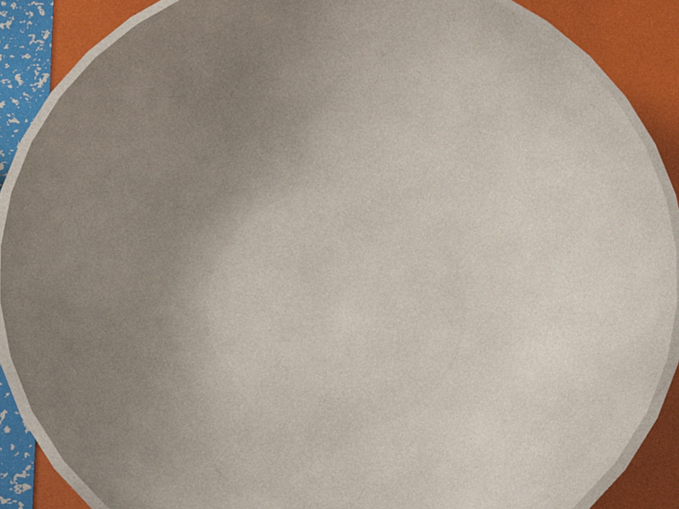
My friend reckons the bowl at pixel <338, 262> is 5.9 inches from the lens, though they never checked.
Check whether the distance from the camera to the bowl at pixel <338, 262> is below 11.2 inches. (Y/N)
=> N
